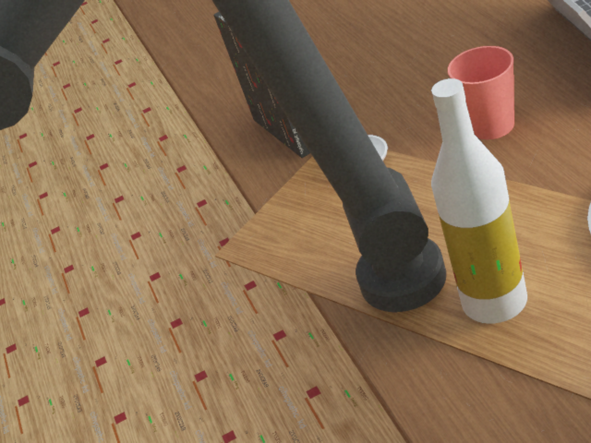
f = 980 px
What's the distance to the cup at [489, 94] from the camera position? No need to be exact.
130cm
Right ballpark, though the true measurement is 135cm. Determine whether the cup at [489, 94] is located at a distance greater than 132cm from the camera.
yes
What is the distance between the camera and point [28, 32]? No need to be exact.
90cm
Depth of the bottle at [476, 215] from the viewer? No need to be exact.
104cm
